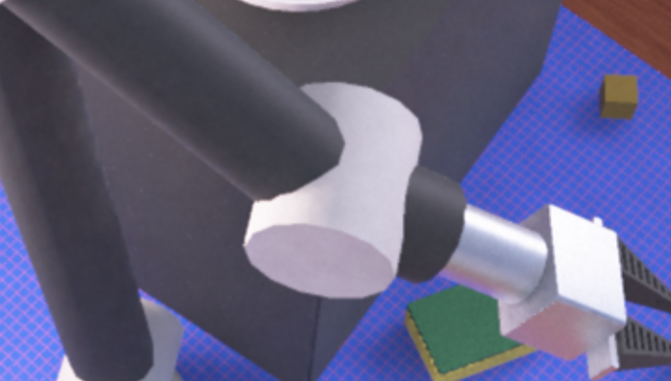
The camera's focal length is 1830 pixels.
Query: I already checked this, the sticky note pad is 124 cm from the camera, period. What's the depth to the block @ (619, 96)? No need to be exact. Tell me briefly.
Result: 167 cm.
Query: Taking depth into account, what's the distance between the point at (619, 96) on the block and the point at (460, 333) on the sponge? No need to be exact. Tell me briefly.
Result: That's roughly 28 cm.
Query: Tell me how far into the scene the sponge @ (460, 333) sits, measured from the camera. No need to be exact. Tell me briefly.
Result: The sponge @ (460, 333) sits about 154 cm away.
